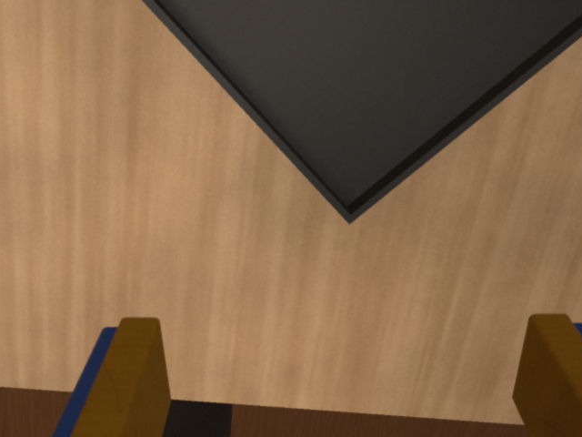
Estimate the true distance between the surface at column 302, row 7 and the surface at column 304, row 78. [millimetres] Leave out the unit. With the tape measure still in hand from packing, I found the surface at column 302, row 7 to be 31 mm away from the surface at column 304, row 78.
31
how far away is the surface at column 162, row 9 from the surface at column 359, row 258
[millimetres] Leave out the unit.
157
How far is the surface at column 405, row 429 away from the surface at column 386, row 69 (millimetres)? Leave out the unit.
1426
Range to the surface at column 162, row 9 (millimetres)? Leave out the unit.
245
